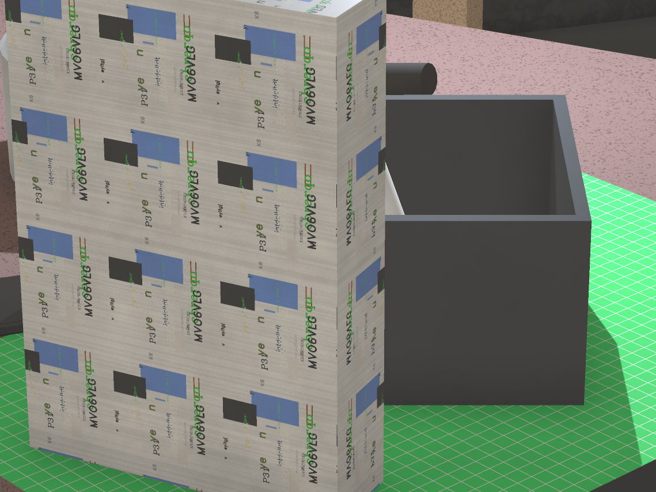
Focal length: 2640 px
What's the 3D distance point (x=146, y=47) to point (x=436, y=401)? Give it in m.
0.3 m
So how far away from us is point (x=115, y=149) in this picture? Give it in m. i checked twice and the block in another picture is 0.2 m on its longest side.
1.4 m
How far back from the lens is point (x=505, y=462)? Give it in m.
1.5 m
